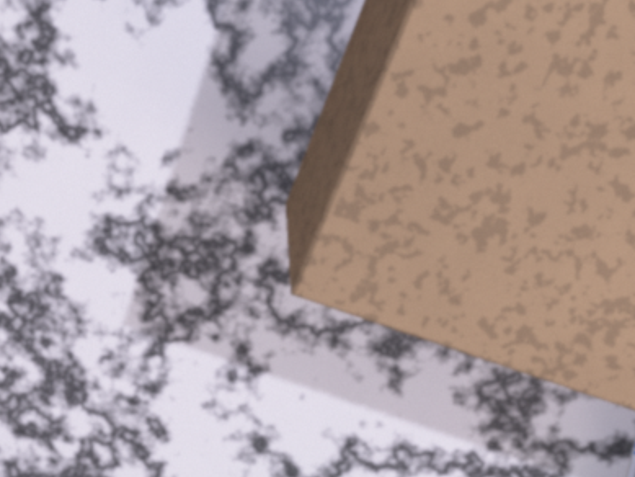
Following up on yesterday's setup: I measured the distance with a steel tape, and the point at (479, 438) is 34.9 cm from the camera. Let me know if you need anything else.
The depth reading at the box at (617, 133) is 20.8 cm.
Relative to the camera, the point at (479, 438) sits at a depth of 34.9 cm.
